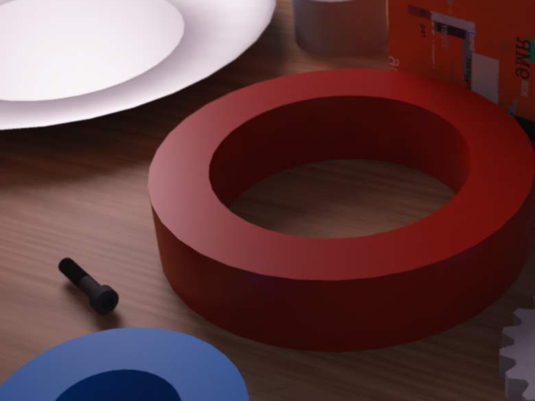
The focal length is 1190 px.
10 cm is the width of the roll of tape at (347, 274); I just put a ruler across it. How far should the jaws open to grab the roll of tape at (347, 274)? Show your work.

Physical size: about 10.0 cm (given)
Answer: 10.0 cm
